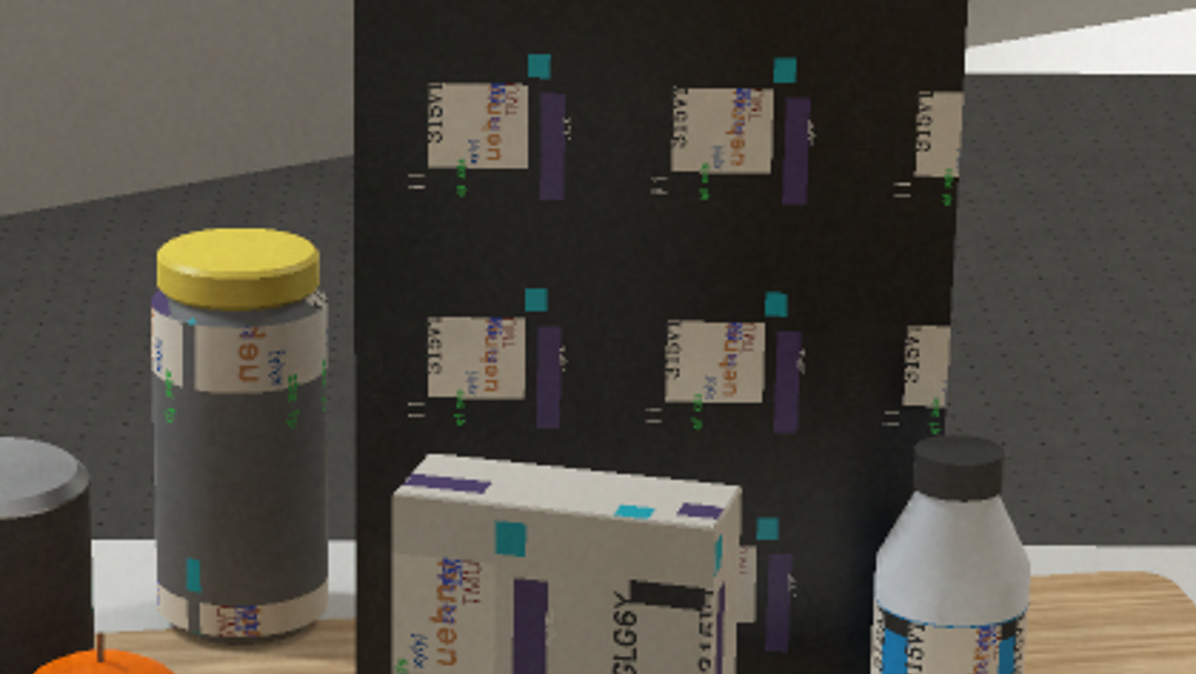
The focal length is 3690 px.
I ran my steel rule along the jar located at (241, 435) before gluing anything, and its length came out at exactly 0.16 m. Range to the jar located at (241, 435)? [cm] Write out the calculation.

True size = 16.0 cm (given)
Edge pixels: (239, 229), (239, 644)
Size in the image = 644 - 229 = 415 px
Depth = focal length * true size / size in the image = 3690 * 16.0 / 415 = 142.3 cm
